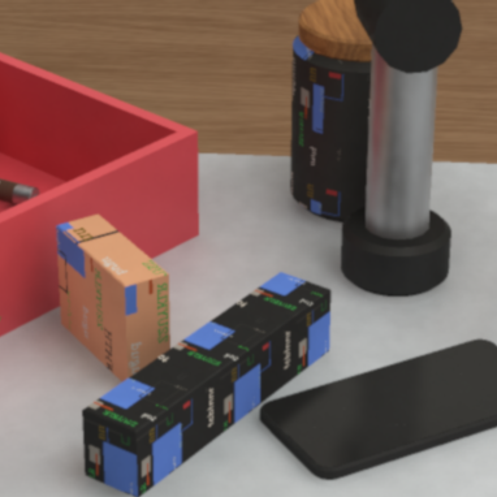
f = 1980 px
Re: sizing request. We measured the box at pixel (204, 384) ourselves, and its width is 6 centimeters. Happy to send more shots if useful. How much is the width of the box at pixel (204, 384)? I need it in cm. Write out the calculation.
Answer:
Real size ≈ 6.0 cm (from the question)
Answer: 6.0 cm
